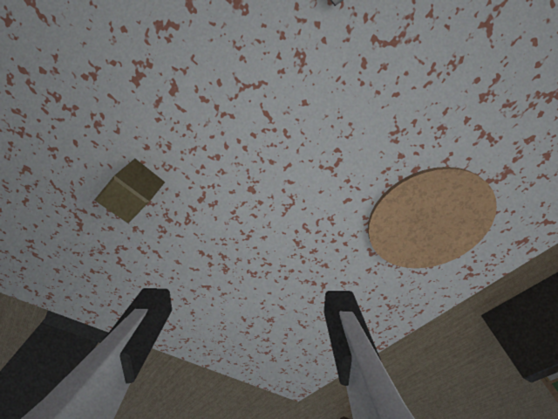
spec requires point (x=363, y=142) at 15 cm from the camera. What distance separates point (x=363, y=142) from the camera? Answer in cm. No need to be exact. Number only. 18
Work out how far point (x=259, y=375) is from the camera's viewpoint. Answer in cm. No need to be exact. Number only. 35
